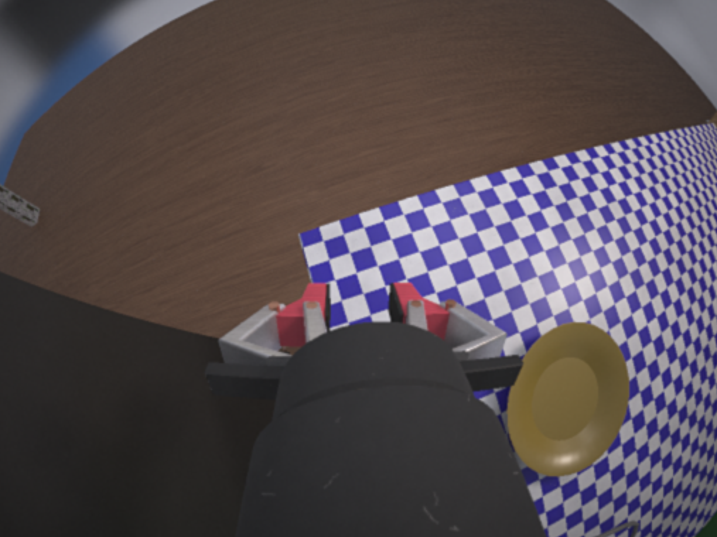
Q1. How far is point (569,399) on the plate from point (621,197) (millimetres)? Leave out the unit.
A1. 264

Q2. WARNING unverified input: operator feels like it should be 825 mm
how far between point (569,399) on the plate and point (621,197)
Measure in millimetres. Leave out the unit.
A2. 264

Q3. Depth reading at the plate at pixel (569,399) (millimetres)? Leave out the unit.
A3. 233

